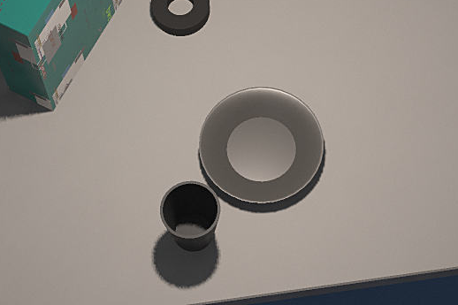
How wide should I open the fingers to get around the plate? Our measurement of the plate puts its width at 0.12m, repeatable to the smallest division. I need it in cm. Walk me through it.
Real size = 12.0 cm (given)
There's nothing to calculate: the width is 12.0 cm.
